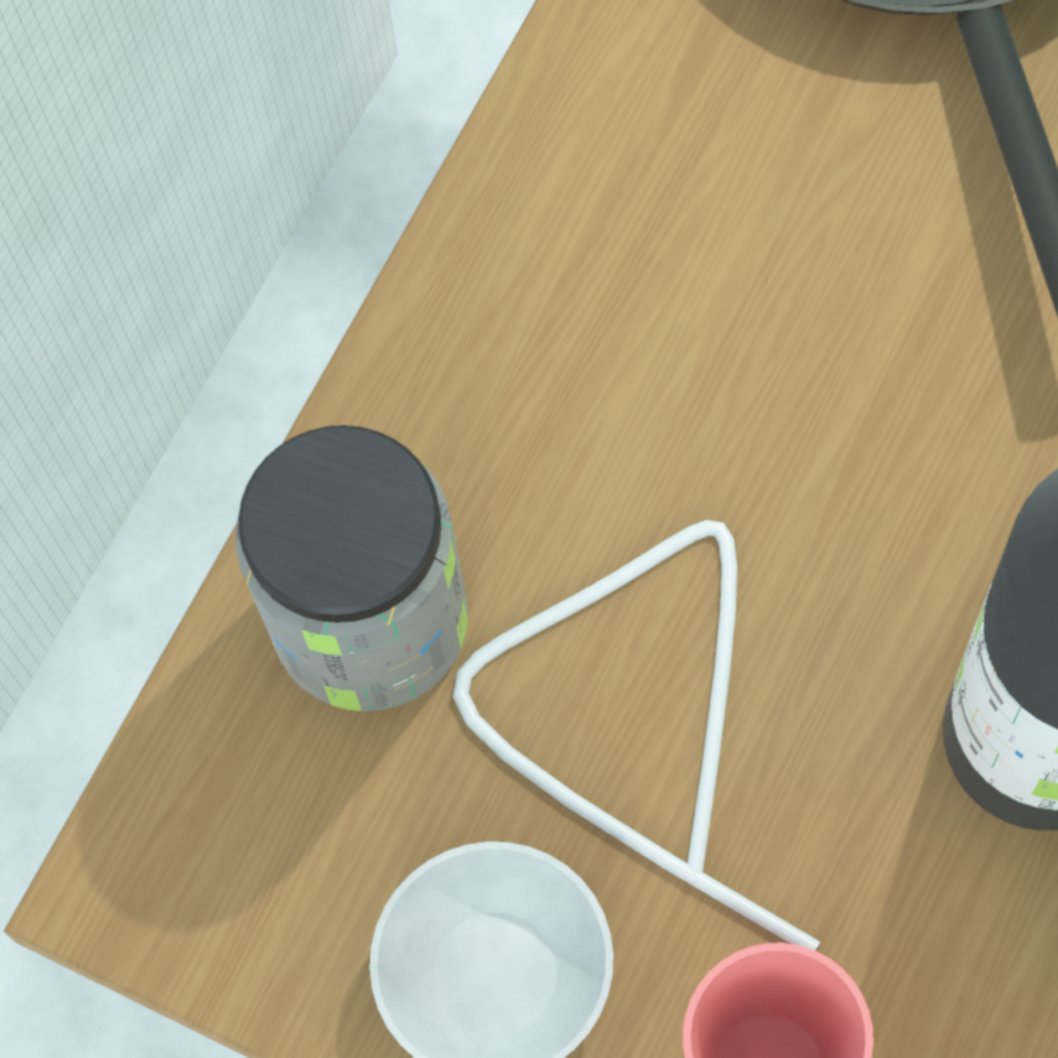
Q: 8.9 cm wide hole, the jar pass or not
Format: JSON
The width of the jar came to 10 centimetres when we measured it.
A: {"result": false}
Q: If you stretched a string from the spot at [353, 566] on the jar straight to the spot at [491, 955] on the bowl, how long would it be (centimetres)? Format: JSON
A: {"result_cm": 23}
